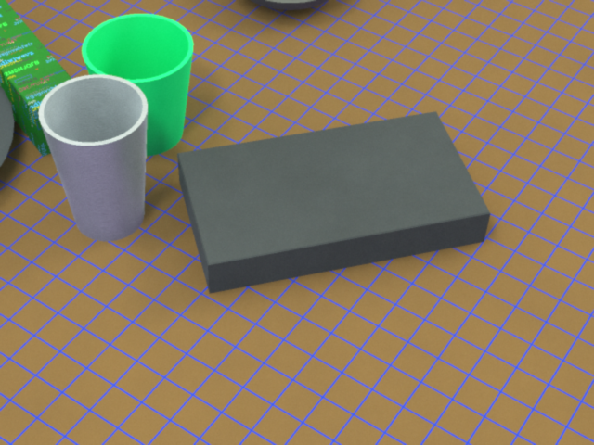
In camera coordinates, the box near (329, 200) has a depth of 72.4 centimeters.
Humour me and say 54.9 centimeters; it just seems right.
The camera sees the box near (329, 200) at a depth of 72.4 centimeters.
